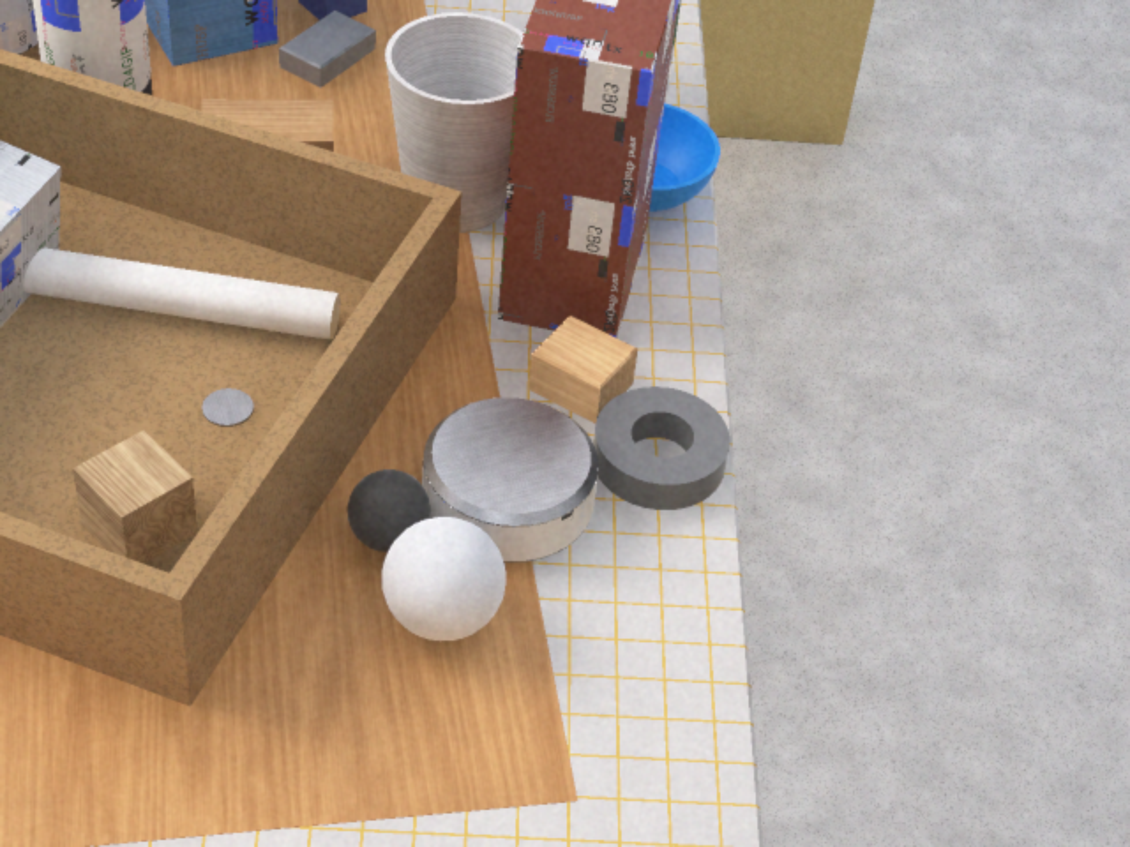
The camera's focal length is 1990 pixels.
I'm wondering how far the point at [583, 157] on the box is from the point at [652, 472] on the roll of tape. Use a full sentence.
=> The direct distance between the point at [652, 472] on the roll of tape and the point at [583, 157] on the box works out to 0.16m.
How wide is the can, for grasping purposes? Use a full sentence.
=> In reality, the can is 0.083m wide.
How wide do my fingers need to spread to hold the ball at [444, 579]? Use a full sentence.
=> Edge to edge, the ball at [444, 579] spans 0.055m.
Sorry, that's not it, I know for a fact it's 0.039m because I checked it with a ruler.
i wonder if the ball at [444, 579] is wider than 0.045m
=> No
